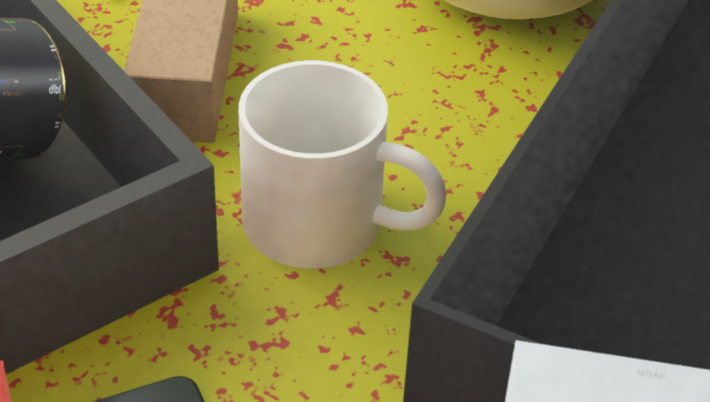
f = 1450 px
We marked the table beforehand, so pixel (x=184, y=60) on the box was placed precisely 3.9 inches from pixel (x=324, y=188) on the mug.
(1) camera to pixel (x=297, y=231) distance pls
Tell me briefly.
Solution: 21.1 inches from the camera.
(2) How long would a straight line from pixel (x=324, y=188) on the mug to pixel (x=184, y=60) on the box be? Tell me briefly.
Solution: You said it's 3.9 inches.
